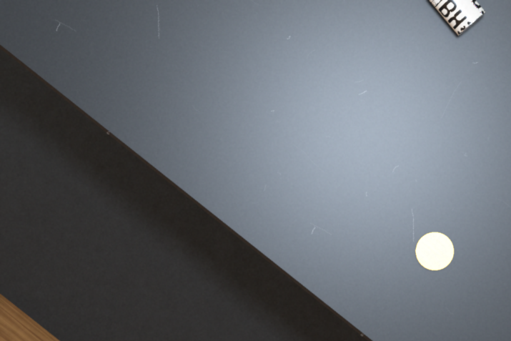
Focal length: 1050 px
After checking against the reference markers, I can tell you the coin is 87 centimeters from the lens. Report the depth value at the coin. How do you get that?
Distance = 87.0 cm (your figure)
No estimate is needed, so the answer is 87.0 cm.
